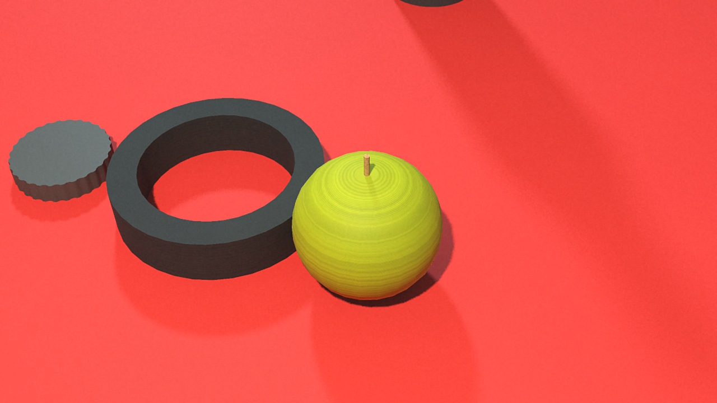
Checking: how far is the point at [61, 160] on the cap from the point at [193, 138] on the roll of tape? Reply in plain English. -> Around 6.7 centimeters, point to point.
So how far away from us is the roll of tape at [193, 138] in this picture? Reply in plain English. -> I'd say 45.9 centimeters.
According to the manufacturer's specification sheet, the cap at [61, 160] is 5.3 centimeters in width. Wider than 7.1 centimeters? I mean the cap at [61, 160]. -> no
